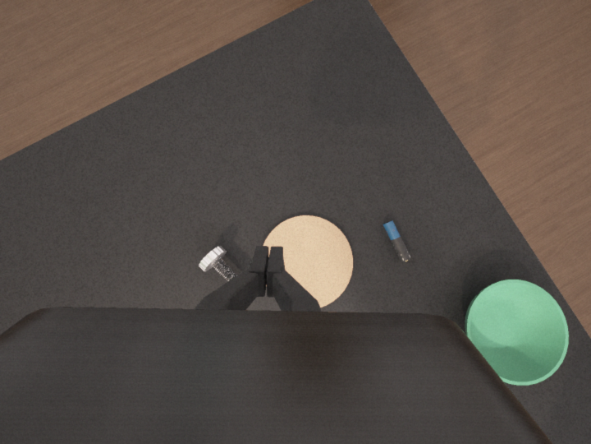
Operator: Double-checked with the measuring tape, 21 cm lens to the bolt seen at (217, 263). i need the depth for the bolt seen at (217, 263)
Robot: According to the information above, 21 cm.
